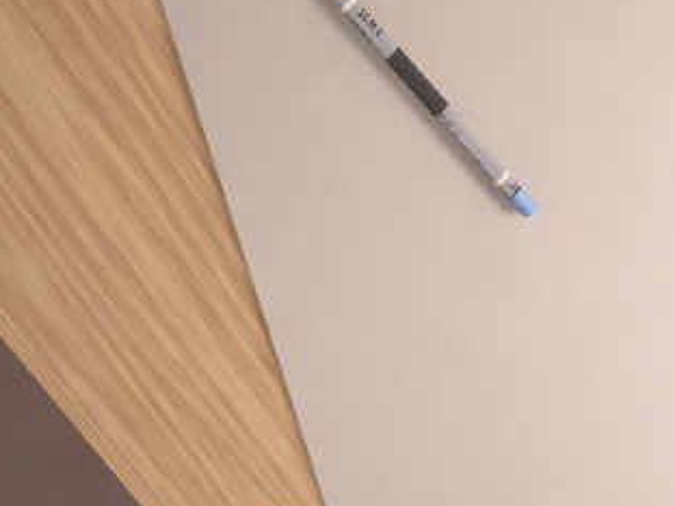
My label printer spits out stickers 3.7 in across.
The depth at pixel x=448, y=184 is 14.3 in.
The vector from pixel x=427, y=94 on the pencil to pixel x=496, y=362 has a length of 5 in.
